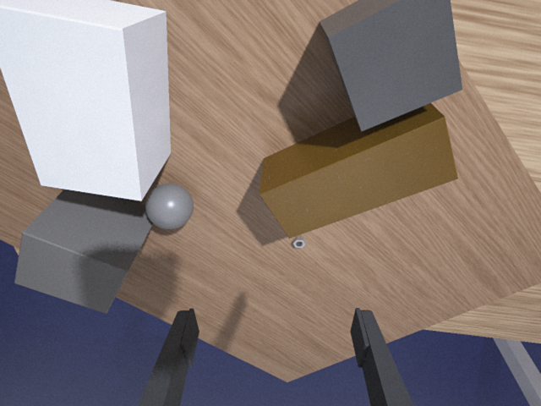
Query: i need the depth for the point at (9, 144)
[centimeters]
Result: 23.8 centimetres
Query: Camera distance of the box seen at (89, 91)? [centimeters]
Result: 14.8 centimetres
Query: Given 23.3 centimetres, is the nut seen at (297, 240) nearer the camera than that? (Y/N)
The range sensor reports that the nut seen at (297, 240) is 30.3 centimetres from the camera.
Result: N
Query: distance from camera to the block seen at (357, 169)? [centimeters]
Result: 19.9 centimetres
